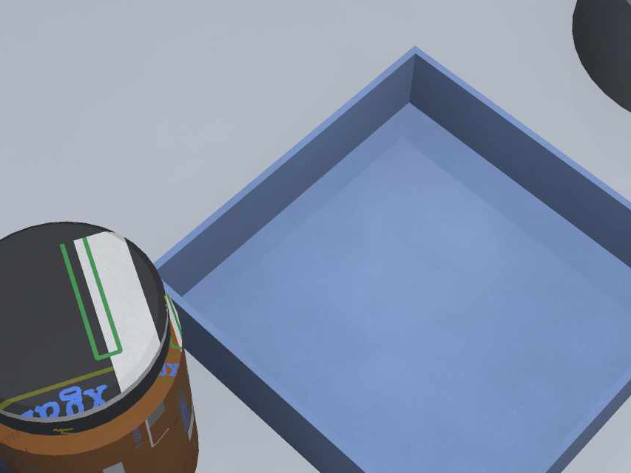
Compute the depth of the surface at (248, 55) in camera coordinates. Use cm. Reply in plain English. Approximately 48.7 cm.
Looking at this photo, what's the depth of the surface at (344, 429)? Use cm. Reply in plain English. 40.4 cm.
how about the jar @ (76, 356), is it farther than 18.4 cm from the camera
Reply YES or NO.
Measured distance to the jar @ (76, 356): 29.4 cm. YES.
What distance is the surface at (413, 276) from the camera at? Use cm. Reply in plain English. The depth is 41.1 cm.
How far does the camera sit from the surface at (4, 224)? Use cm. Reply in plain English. Depth: 42.2 cm.
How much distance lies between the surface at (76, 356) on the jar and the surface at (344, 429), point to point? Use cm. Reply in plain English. Straight line: 11.4 cm.
